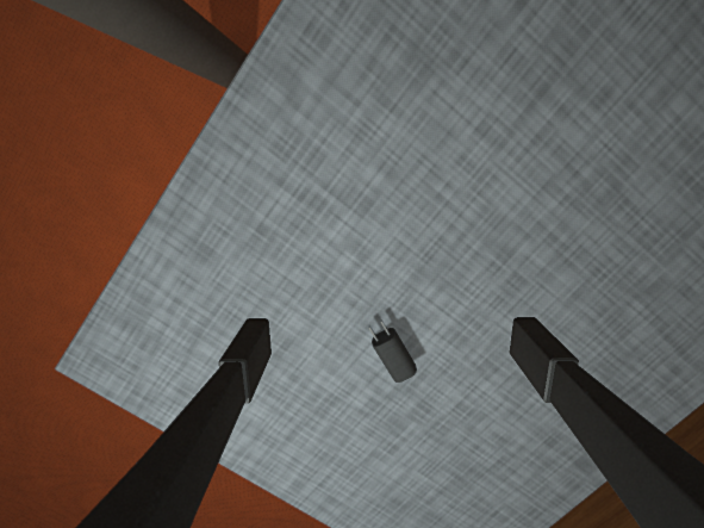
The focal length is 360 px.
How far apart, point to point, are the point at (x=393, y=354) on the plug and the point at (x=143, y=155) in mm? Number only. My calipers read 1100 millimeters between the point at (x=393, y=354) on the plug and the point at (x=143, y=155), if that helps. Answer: 1100
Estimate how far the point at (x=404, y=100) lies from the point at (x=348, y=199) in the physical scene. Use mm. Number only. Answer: 119
